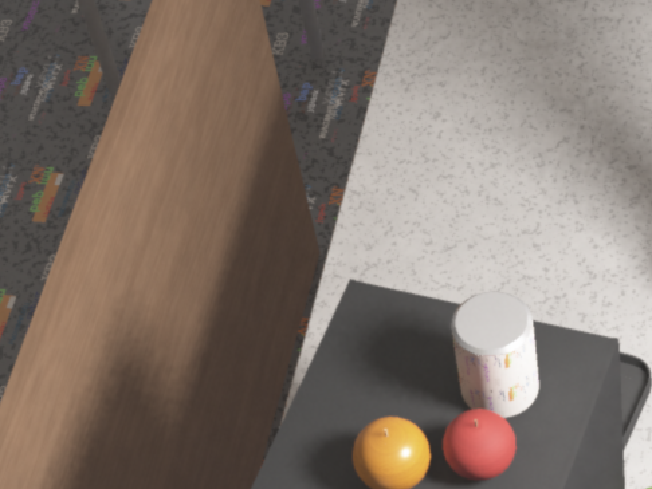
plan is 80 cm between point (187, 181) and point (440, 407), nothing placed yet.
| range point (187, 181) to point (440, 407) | 82 cm. |
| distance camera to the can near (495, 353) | 171 cm. |
